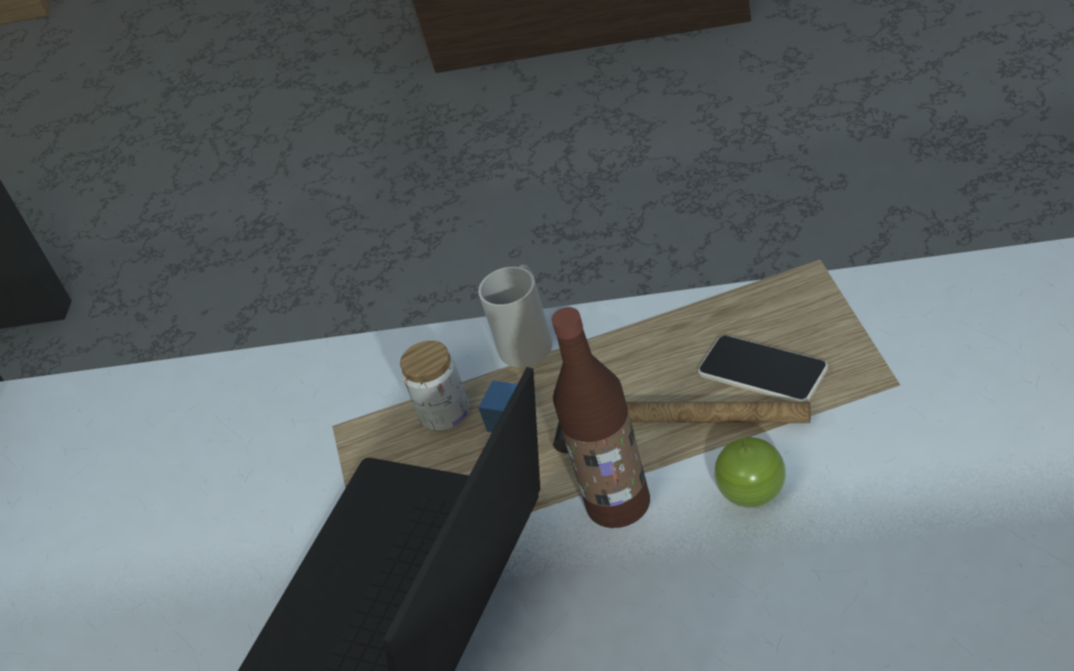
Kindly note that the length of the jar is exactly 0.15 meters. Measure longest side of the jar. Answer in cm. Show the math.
Physical size ≈ 15.0 cm (given)
No estimate is needed, so the answer is 15.0 cm.
